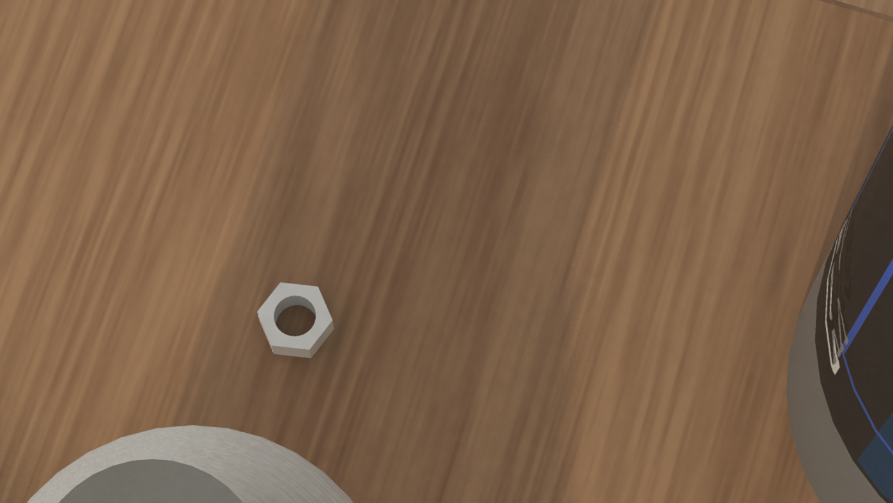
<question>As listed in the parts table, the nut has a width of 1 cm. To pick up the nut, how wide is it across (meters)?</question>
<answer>0.01 m</answer>
